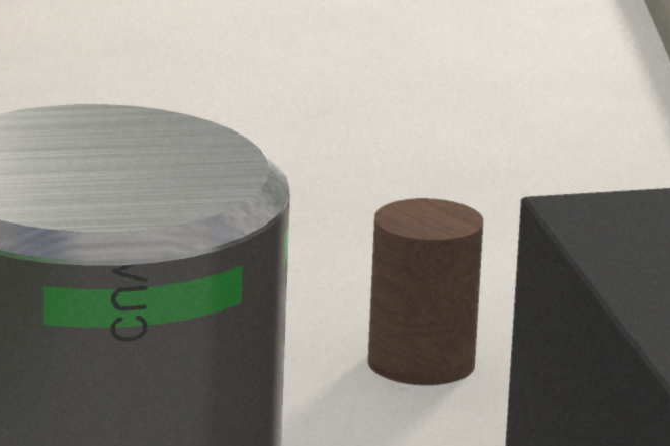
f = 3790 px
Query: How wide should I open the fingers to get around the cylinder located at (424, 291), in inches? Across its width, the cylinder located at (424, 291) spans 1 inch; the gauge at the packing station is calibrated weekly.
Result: 1
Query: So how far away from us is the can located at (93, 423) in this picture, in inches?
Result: 28.3
